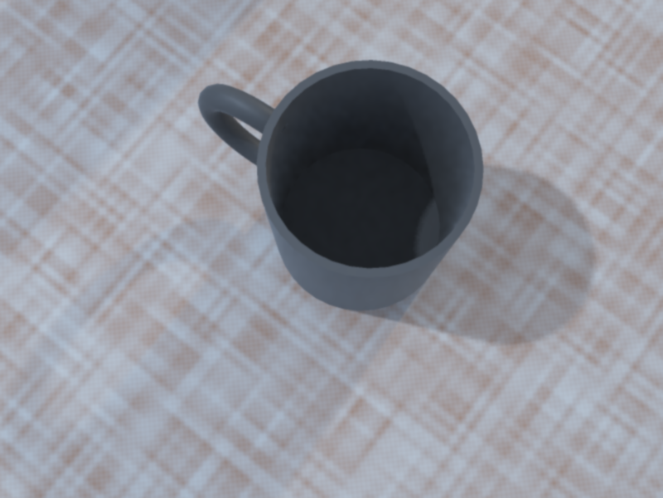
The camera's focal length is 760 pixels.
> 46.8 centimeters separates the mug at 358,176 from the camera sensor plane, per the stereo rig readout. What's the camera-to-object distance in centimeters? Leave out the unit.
46.8
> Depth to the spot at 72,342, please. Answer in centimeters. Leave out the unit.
45.3
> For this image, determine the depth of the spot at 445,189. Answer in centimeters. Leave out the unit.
42.9
